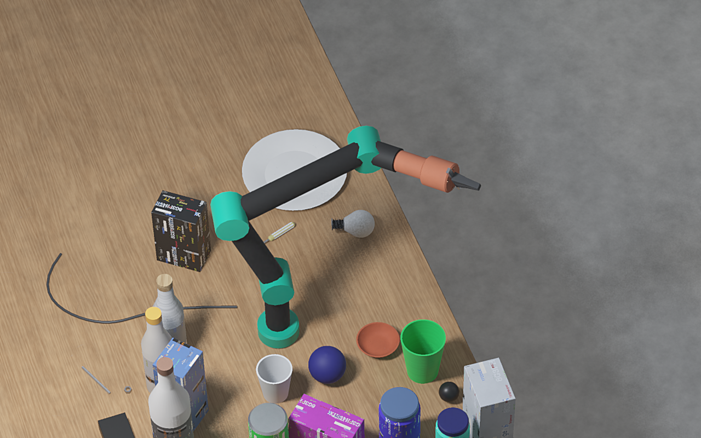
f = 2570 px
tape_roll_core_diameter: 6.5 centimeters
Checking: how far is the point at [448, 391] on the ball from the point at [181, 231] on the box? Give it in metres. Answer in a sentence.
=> In the real scene, the point at [448, 391] on the ball and the point at [181, 231] on the box are separated by 0.62 meters, point to point.
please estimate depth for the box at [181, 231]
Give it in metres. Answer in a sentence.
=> The box at [181, 231] has a depth from the camera of 5.05 meters.
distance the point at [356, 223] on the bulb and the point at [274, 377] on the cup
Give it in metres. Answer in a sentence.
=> As the crow flies, the point at [356, 223] on the bulb to the point at [274, 377] on the cup is 0.39 meters.
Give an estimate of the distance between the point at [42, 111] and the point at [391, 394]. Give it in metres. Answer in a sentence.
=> The 3D distance between the point at [42, 111] and the point at [391, 394] comes to 1.1 meters.
